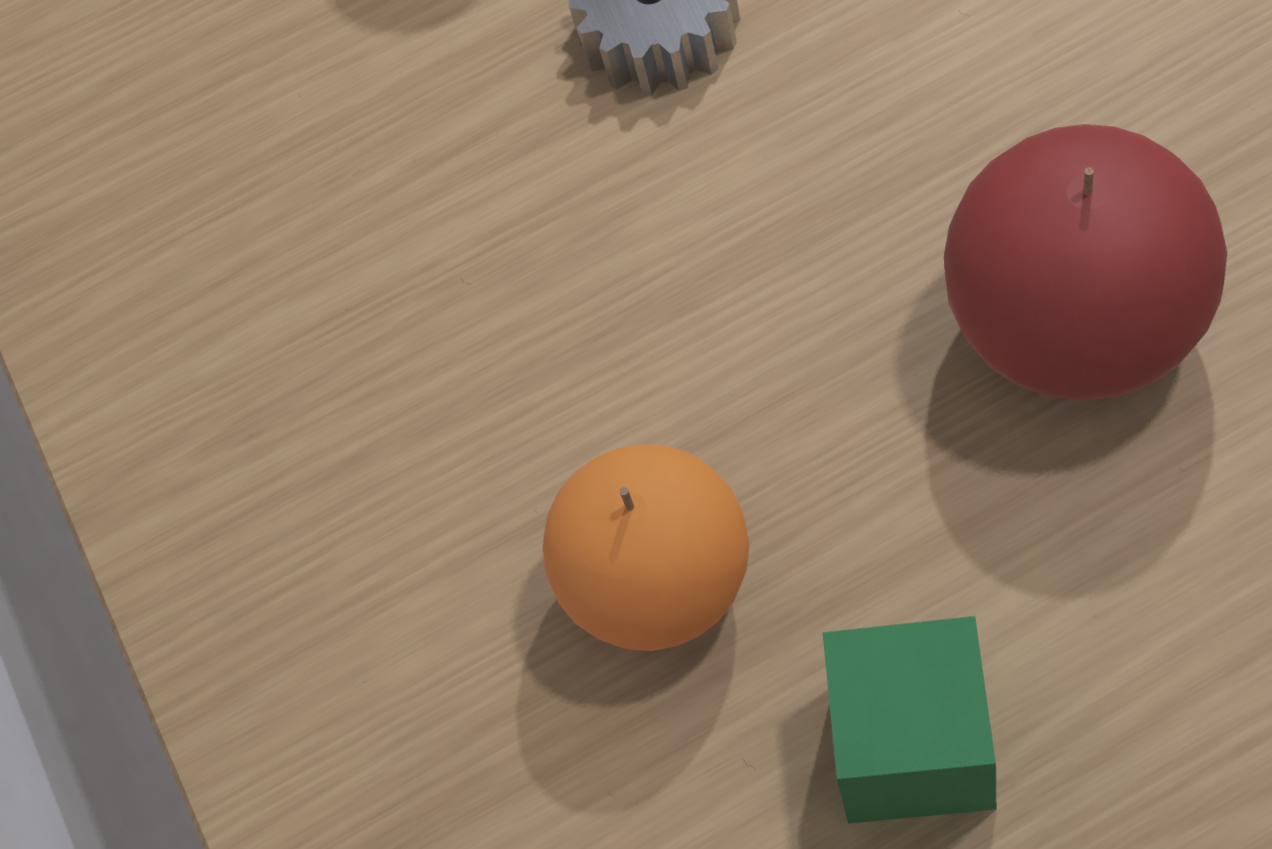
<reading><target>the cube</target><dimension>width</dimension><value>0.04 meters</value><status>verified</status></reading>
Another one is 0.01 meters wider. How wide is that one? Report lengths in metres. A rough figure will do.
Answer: That comes to 0.05 meters.
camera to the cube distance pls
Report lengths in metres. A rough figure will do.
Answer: The camera is 0.51 meters from the cube.
